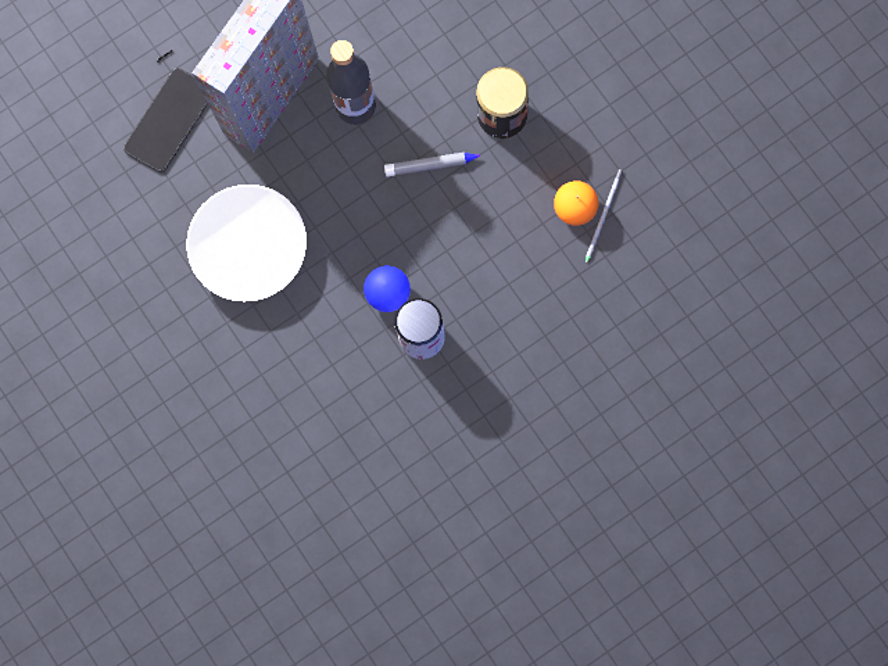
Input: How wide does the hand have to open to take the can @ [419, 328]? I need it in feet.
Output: Around 0.2 feet
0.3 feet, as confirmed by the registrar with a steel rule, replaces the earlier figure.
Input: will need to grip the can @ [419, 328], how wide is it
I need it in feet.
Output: 0.3 feet
